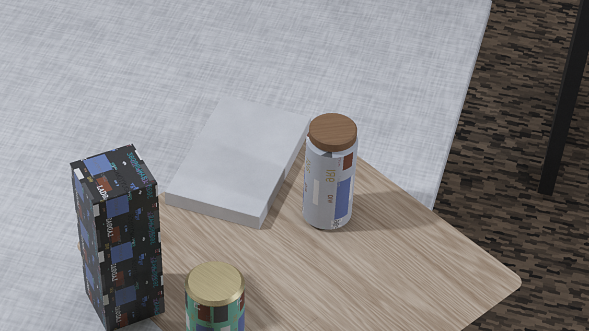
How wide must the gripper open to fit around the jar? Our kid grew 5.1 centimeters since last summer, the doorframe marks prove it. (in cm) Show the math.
Distance ≈ 155.0 cm
Opposite edges: (304, 169), (355, 172)
Apparent span = sqrt((355 - 304)^2 + (172 - 169)^2) = 51 px
Focal length ≈ 1270 px
Physical span = distance * apparent span / focal length = 155.0 * 51 / 1270 = 6.2 cm
